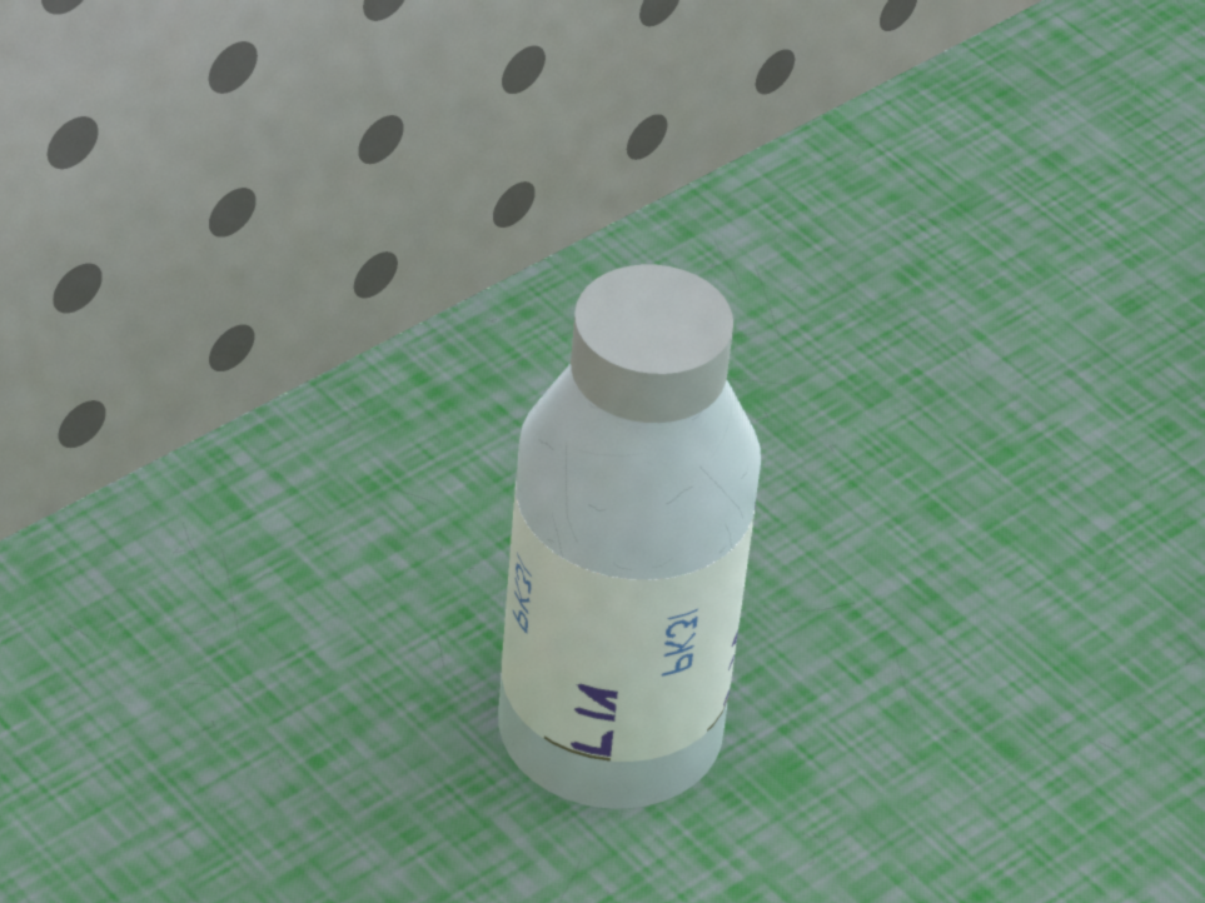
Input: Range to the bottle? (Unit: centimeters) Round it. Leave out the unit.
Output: 78
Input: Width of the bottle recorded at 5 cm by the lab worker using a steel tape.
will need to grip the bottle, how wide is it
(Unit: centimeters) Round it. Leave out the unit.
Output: 5
